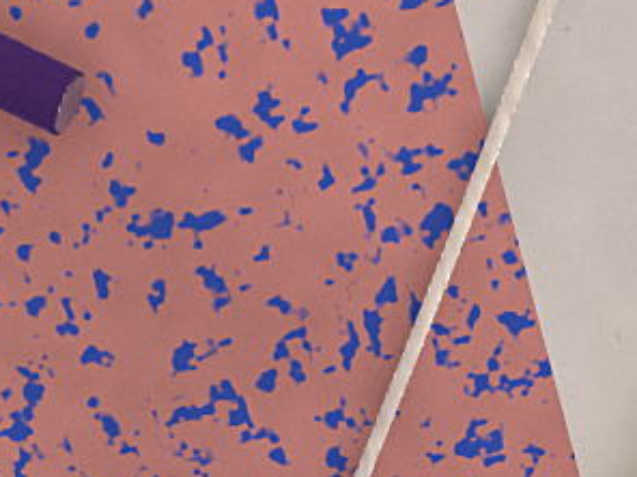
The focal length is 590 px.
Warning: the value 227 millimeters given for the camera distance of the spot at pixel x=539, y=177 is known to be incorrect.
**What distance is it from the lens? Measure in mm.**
144 mm

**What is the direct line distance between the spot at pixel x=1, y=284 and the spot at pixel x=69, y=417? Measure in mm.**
37 mm

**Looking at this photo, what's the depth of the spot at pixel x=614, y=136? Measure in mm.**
145 mm

